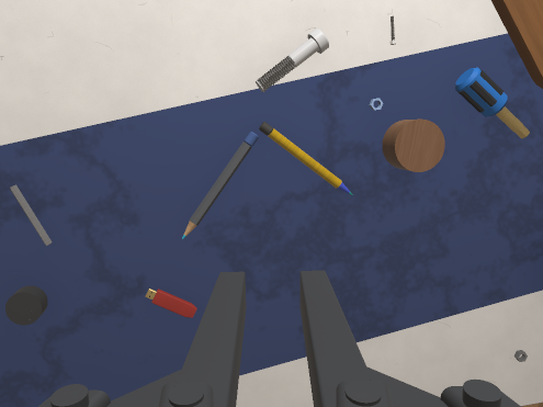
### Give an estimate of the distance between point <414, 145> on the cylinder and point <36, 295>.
33 centimeters

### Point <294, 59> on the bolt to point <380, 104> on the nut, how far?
8.6 centimeters

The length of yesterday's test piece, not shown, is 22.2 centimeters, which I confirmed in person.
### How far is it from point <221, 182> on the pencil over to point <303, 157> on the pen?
7.2 centimeters

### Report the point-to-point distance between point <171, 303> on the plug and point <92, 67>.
20.4 centimeters

